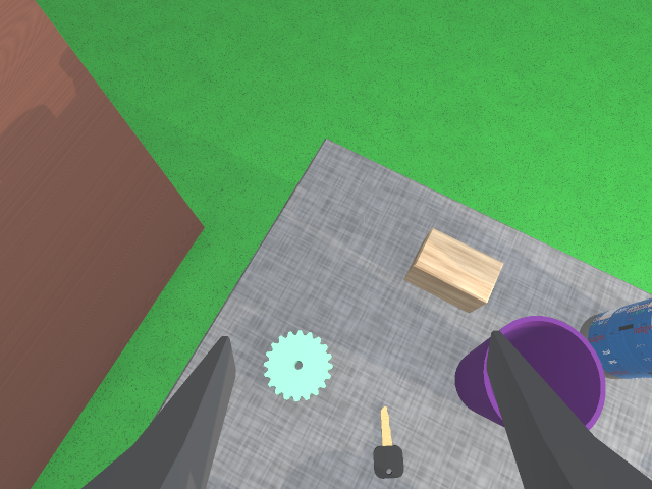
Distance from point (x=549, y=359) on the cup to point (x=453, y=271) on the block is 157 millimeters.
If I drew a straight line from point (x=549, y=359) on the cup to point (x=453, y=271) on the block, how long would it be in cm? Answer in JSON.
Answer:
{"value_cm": 15.7}
